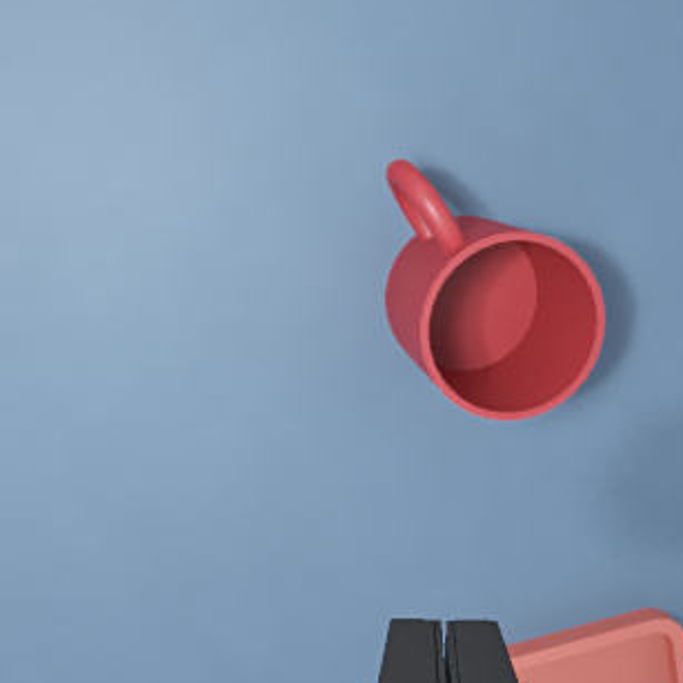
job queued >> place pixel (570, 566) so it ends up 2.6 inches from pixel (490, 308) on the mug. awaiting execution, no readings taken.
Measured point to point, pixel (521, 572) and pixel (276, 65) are 10.3 inches apart.
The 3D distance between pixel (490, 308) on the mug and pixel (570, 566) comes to 5.5 inches.
